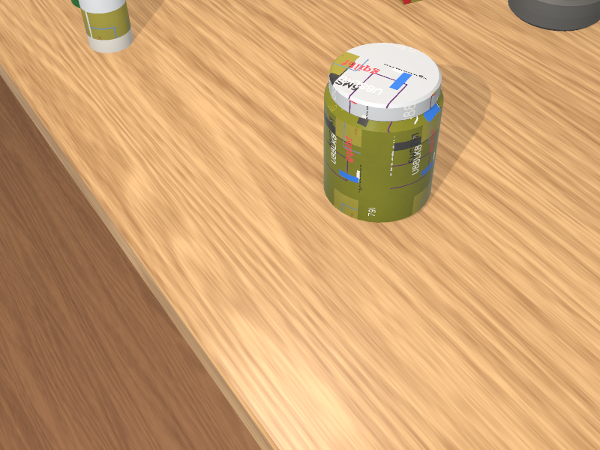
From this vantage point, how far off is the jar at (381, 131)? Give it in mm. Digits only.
534
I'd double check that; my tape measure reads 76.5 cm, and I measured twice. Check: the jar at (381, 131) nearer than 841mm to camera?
Yes
